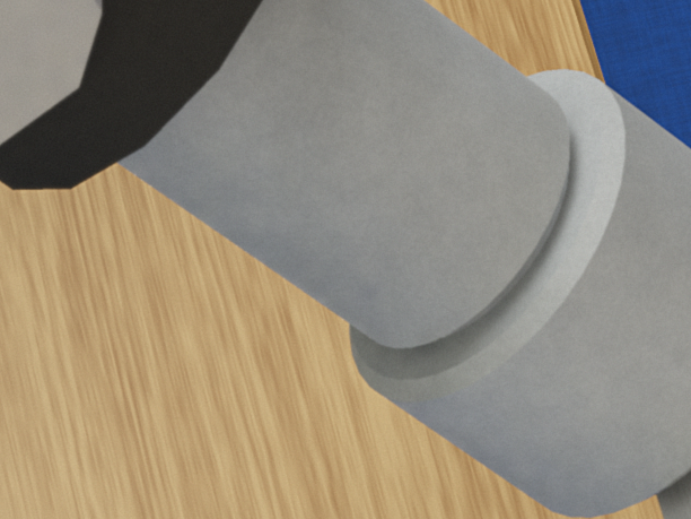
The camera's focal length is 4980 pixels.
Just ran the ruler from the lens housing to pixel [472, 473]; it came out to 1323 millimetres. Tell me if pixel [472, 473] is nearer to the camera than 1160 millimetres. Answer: no
